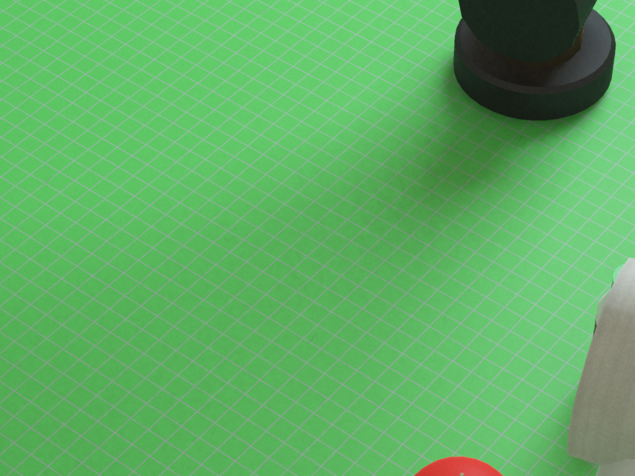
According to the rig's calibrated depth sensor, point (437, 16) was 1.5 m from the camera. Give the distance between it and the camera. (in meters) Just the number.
1.5
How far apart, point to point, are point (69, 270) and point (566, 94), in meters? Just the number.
0.4
